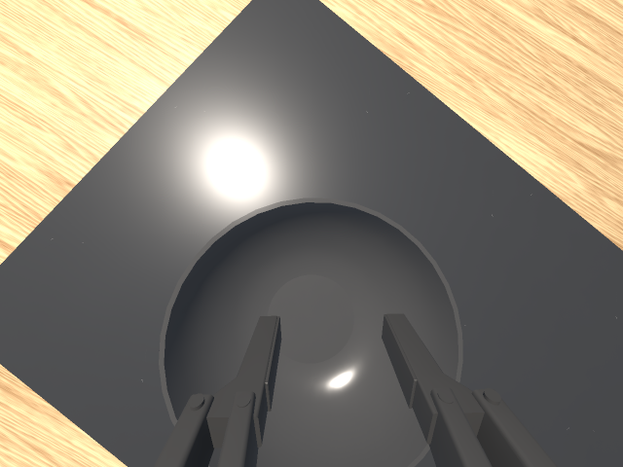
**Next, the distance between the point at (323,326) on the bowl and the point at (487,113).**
25.9 centimeters

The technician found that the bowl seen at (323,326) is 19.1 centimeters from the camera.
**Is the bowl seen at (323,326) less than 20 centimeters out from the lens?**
Yep

